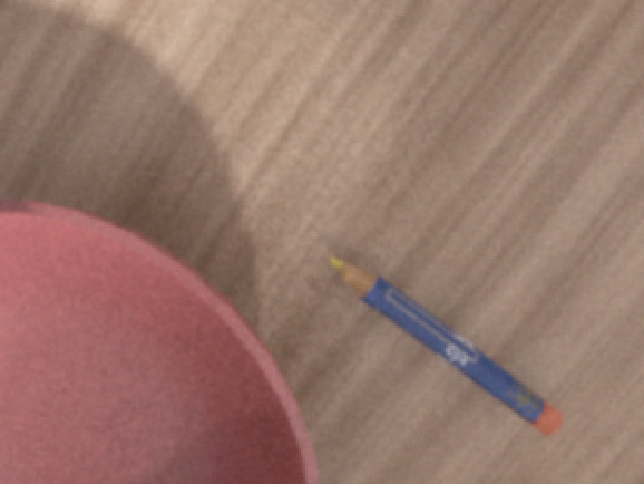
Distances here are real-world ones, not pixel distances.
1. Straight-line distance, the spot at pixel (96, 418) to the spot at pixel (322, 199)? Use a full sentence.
The Euclidean distance from the spot at pixel (96, 418) to the spot at pixel (322, 199) measures 9.9 cm.
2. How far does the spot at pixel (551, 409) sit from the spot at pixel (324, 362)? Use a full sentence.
The vector from the spot at pixel (324, 362) to the spot at pixel (551, 409) has a length of 7.2 cm.
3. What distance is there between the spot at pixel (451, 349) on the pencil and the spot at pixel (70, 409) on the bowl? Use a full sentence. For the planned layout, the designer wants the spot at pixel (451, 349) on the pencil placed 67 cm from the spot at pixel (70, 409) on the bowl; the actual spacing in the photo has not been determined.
The direct distance between the spot at pixel (451, 349) on the pencil and the spot at pixel (70, 409) on the bowl works out to 12.1 cm.
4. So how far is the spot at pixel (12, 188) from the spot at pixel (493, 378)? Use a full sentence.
Between the spot at pixel (12, 188) and the spot at pixel (493, 378), the distance is 15.5 cm.
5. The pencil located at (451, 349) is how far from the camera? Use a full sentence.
The range from the camera to the pencil located at (451, 349) is 18.6 cm.
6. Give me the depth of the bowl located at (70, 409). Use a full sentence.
Measured from the camera, the bowl located at (70, 409) is 19.9 cm away.
